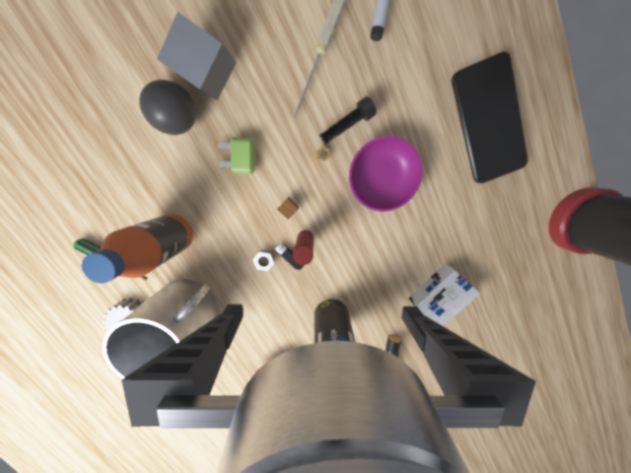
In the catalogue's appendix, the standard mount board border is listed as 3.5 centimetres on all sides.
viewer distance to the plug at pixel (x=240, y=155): 31 centimetres.
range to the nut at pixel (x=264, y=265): 36.3 centimetres.
